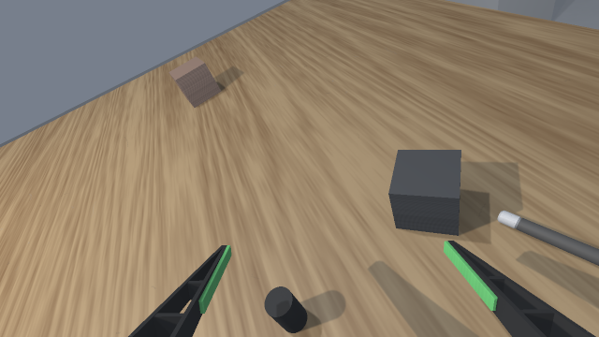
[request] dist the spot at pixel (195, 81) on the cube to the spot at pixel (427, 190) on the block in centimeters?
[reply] 36.3
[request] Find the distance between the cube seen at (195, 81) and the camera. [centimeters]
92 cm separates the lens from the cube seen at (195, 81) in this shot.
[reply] 92
